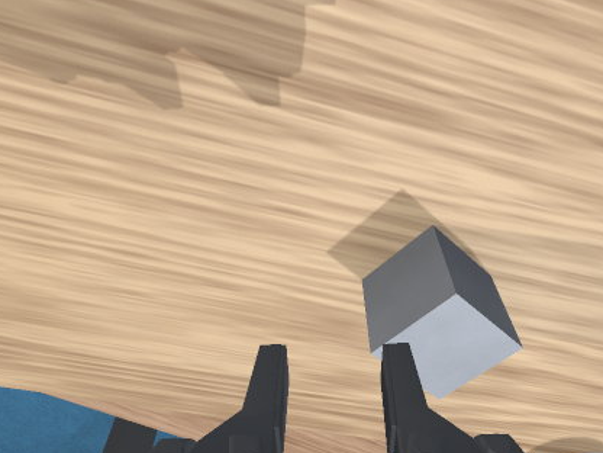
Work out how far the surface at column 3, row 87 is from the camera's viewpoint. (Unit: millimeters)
Approx. 186 millimeters
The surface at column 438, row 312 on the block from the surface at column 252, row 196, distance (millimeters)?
Approx. 87 millimeters
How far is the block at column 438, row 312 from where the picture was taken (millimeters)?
Approx. 187 millimeters
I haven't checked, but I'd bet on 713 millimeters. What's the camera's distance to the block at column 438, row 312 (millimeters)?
Approx. 187 millimeters
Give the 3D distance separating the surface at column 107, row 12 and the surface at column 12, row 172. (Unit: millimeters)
Approx. 78 millimeters
